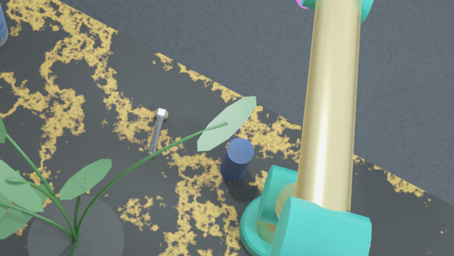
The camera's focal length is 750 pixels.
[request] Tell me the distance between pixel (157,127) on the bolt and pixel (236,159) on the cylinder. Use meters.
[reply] approx. 0.158 metres
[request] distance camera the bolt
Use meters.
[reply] approx. 1.211 metres
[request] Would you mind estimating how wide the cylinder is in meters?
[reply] approx. 0.039 metres
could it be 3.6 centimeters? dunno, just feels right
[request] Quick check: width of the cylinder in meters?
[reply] approx. 0.039 metres
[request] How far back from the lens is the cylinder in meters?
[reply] approx. 1.129 metres
